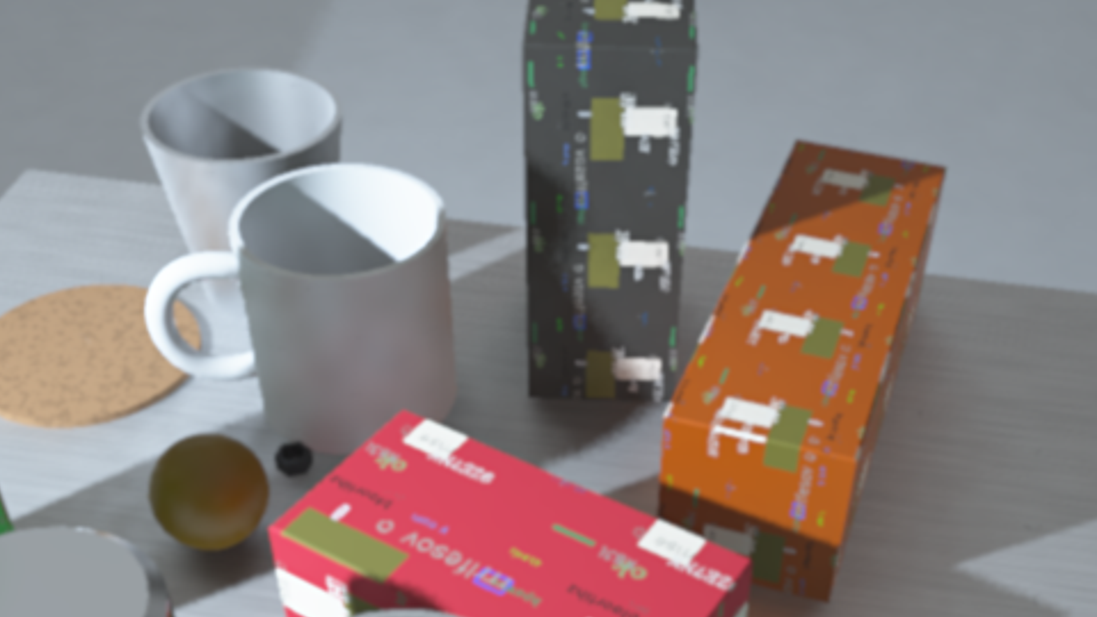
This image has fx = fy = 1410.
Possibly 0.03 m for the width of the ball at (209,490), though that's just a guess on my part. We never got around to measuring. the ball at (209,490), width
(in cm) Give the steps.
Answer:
Depth ≈ 50.5 cm
Endpoints: (149, 491), (268, 491)
Span in pixels = 268 − 149 = 119 px
Actual span = depth × span in pixels / focal length = 50.5 × 119 / 1410 = 4.3 cm
